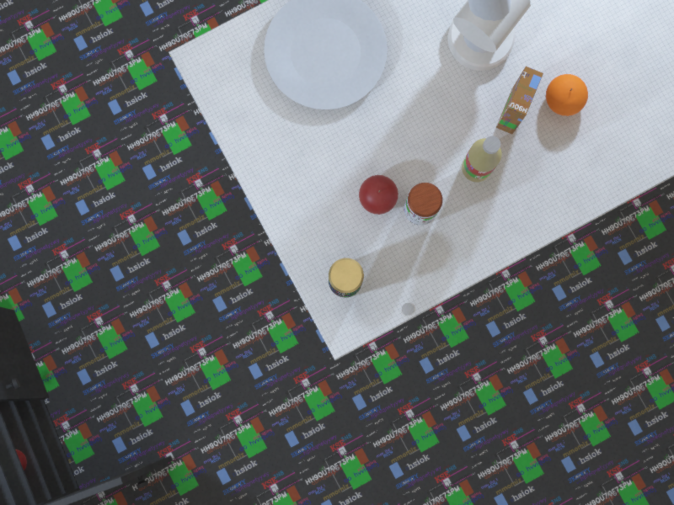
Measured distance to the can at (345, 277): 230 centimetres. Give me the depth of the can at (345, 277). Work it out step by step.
Distance ≈ 230.0 cm (as stated)
There's nothing to calculate: the depth is 230.0 cm.
